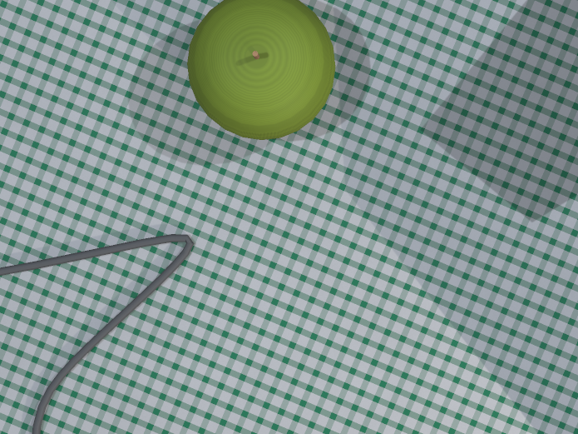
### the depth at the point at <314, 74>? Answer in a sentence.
The range from the camera to the point at <314, 74> is 0.519 meters.

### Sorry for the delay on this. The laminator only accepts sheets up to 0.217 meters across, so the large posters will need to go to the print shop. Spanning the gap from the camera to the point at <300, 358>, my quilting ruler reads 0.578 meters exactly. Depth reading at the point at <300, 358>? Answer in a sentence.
The depth of the point at <300, 358> is 0.578 meters.

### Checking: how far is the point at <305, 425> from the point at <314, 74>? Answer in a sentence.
A string stretched from the point at <305, 425> to the point at <314, 74> would measure 0.188 meters.

